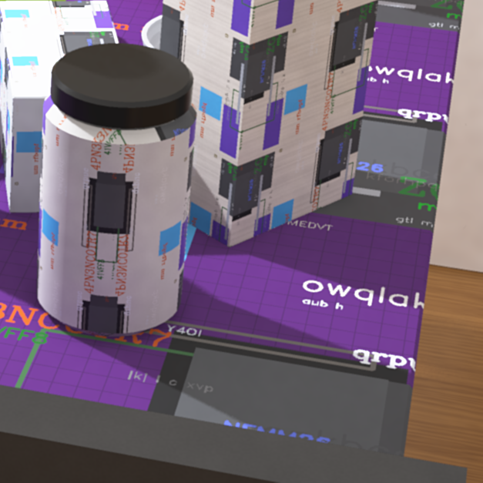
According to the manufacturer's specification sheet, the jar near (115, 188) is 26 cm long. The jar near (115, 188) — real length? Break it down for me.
True span ≈ 26.0 cm (given)
There's nothing to calculate: the length is 26.0 cm.
